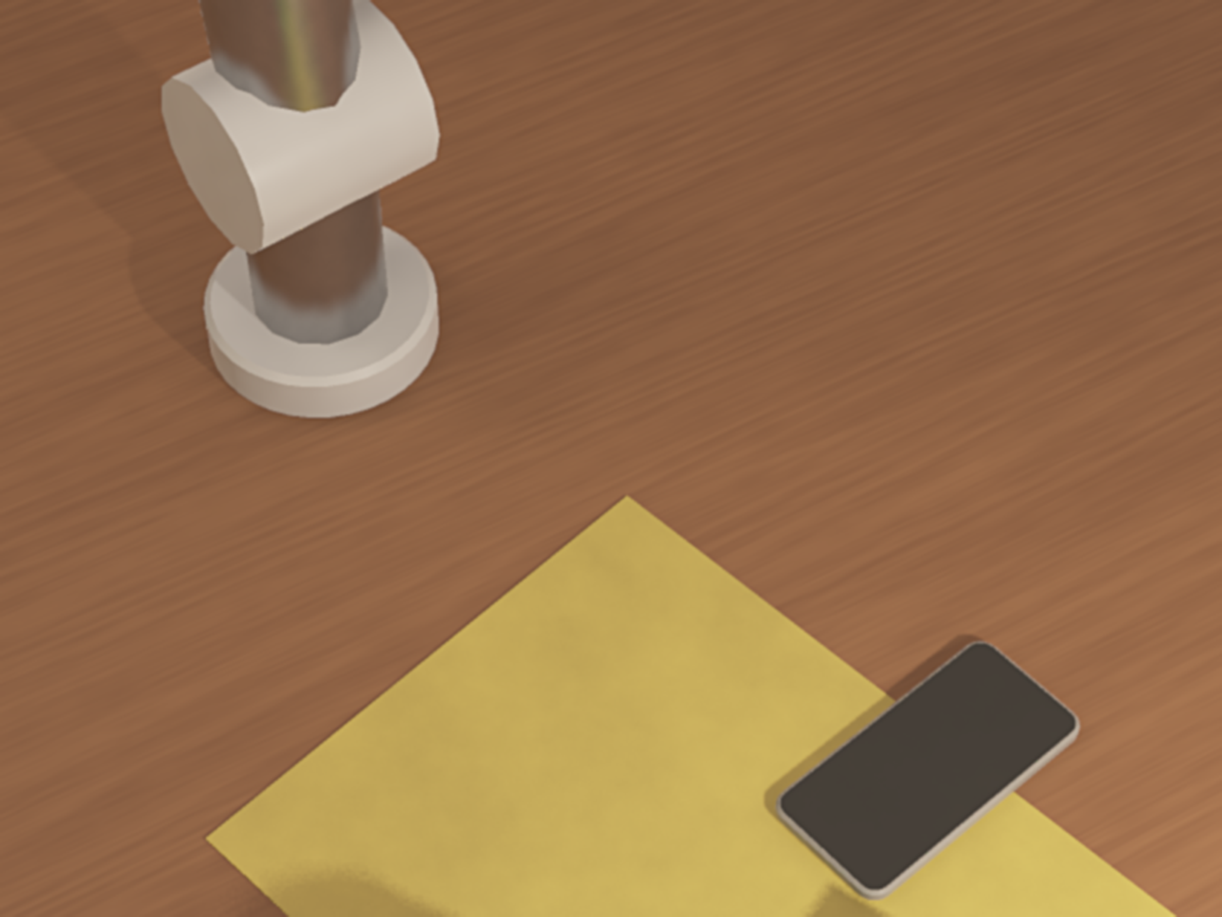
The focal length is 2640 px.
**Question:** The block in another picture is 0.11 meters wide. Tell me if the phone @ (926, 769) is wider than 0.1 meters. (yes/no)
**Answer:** No.

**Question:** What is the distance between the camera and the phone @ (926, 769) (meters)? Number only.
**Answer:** 1.37

